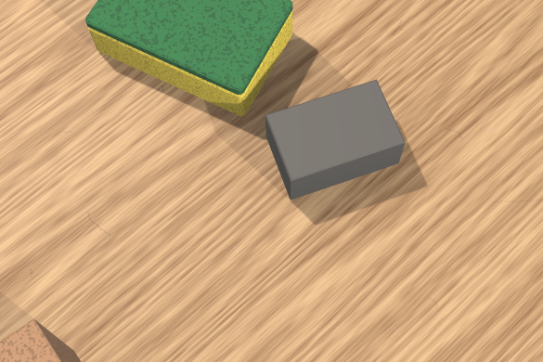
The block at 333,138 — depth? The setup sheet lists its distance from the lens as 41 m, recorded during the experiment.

About 41 cm, going by the photo. Is 41 m a typo?

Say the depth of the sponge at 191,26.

~42.9 cm.

